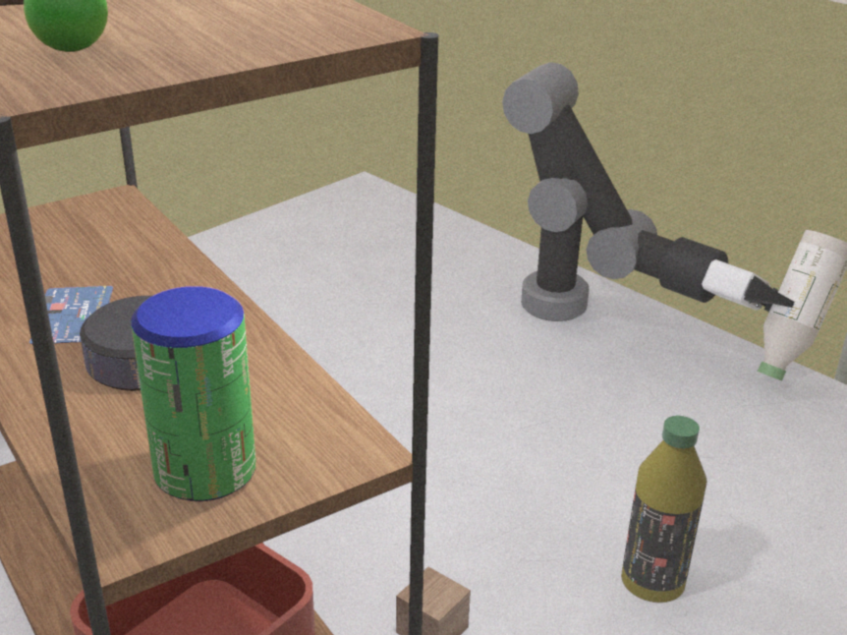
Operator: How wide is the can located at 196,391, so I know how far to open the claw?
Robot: 0.063 m
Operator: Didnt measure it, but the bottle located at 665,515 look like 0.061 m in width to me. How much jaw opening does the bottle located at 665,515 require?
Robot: 0.059 m
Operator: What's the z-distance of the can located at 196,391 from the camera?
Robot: 0.636 m
